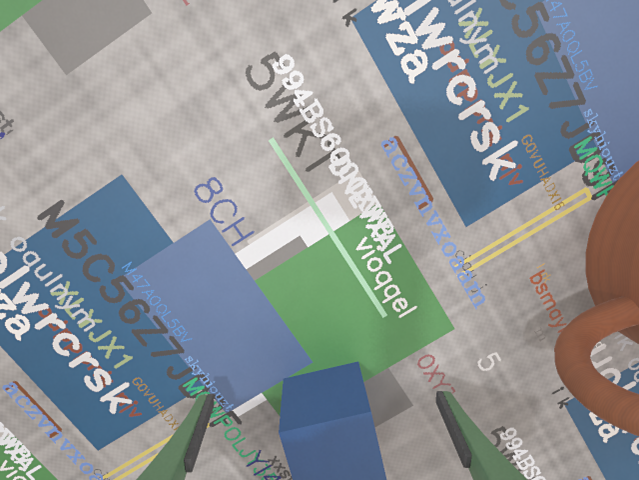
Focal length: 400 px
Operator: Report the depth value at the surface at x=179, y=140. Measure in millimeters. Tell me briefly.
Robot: Estimated at 137 mm.
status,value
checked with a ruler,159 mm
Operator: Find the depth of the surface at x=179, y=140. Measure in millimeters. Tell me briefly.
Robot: It's 159 mm, as stated.
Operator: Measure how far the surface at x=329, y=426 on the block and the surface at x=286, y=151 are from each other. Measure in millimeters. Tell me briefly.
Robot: 108 mm
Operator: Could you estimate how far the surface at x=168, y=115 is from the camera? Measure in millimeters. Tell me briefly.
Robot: The camera is 157 mm from the surface at x=168, y=115.
